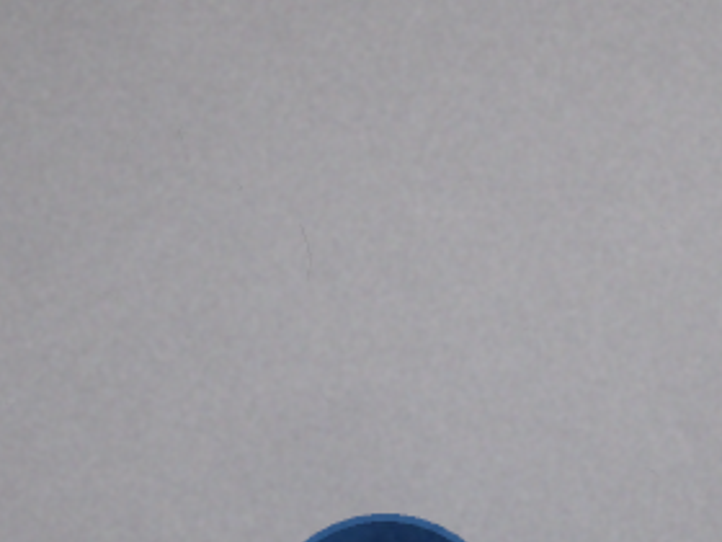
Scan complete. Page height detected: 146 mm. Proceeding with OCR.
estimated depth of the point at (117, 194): 615 mm.
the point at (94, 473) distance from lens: 518 mm.
